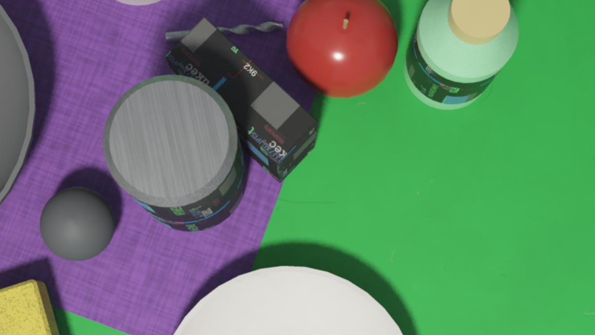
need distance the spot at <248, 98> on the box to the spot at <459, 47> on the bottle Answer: about 11.5 cm
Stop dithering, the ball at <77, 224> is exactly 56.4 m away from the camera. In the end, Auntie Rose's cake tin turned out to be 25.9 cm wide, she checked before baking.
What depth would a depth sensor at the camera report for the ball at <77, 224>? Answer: 56.4 m can't be right. It looks like about 56.4 cm.
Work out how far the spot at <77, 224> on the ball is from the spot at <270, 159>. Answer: about 11.4 cm
